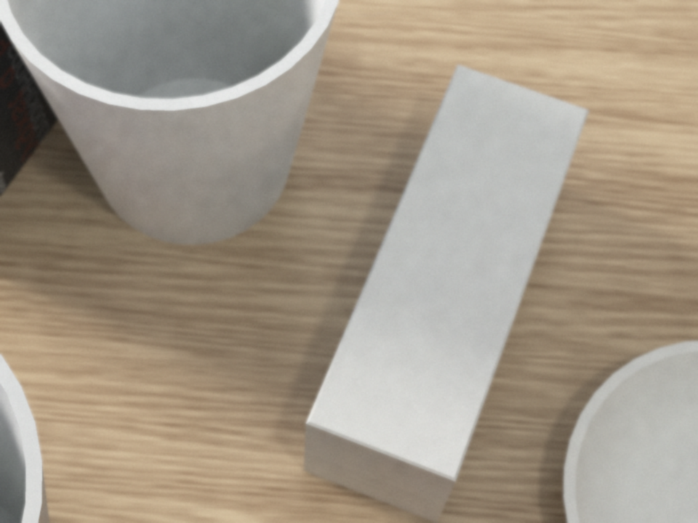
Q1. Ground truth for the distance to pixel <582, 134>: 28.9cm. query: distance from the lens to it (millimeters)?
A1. 289 mm

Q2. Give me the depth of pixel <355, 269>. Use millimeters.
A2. 272 mm

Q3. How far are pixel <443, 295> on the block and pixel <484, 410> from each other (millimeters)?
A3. 35 mm

